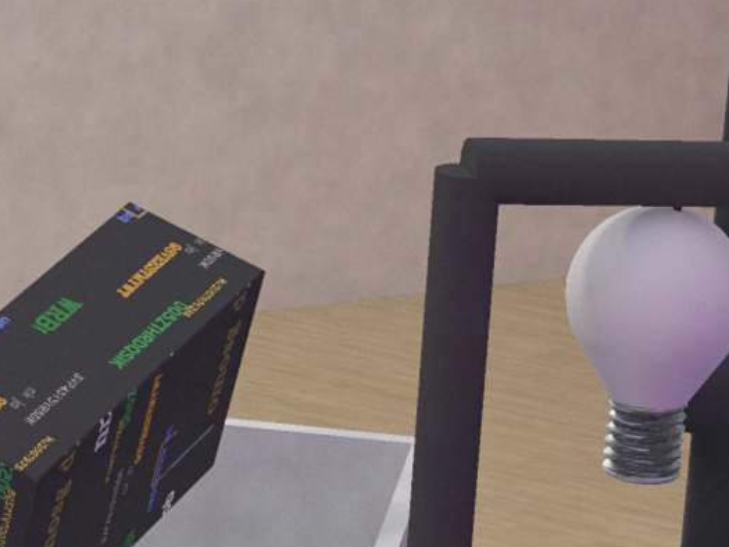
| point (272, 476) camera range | 147.9cm |
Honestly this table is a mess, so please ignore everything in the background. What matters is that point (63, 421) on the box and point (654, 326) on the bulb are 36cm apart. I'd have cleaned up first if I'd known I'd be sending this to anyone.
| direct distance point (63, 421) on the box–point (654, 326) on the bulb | 36cm |
